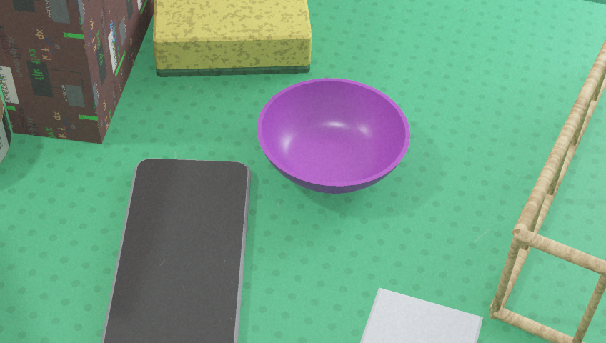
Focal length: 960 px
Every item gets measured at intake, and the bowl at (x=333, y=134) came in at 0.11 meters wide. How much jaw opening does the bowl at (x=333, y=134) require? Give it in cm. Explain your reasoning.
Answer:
Actual size = 11.0 cm (from the question)
Answer: 11.0 cm
